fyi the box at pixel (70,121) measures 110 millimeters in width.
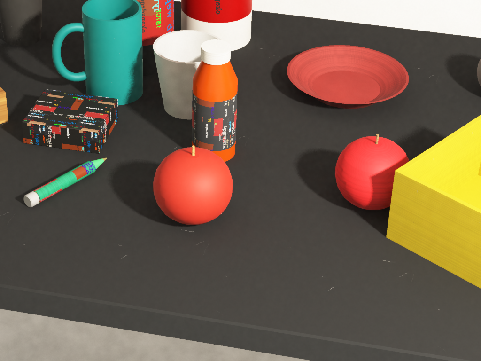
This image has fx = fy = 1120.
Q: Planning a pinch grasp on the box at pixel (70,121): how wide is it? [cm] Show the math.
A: Physical span = 11.0 cm (given)
Answer: 11.0 cm
